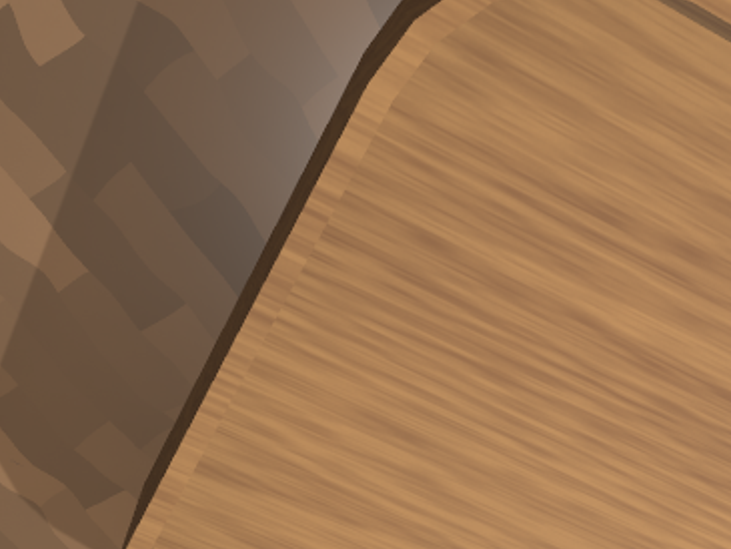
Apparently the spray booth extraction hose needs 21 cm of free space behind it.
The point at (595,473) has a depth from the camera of 21.7 cm.
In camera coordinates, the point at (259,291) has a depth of 16.1 cm.
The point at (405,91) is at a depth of 17.6 cm.
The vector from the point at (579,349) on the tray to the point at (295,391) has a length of 7 cm.
